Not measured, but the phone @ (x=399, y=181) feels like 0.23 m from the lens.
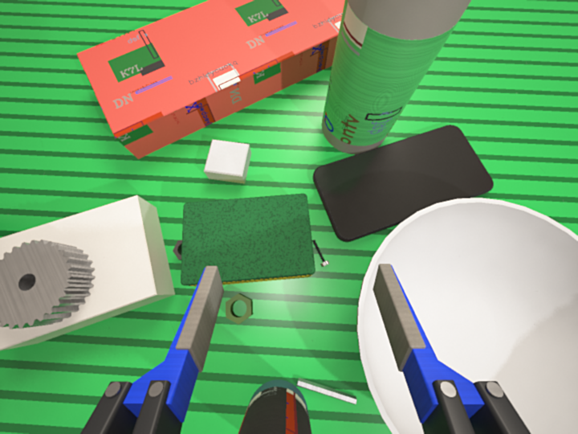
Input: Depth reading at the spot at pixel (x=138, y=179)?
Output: around 0.234 m
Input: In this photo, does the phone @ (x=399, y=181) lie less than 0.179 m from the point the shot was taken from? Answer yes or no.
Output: no
